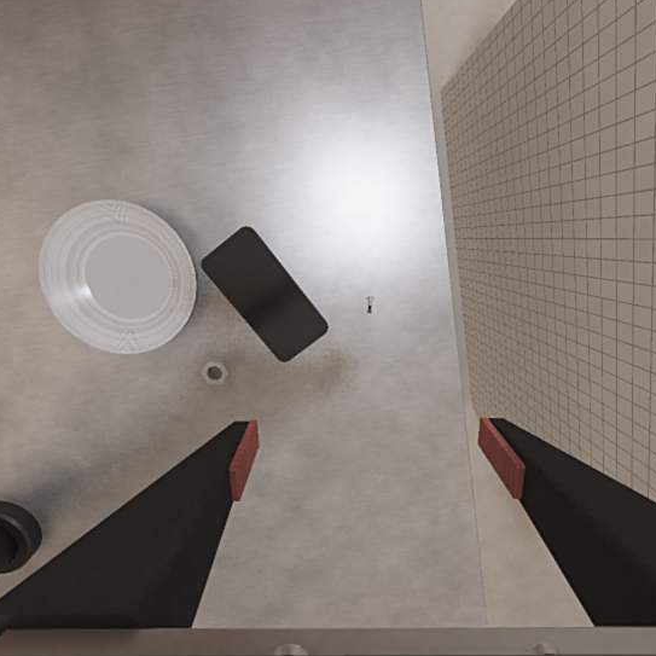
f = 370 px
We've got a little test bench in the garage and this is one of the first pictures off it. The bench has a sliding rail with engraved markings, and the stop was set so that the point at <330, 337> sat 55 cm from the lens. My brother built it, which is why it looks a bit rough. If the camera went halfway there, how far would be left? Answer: 27.5 cm
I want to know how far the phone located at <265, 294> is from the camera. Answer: 52.2 cm
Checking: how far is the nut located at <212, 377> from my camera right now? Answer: 54.8 cm
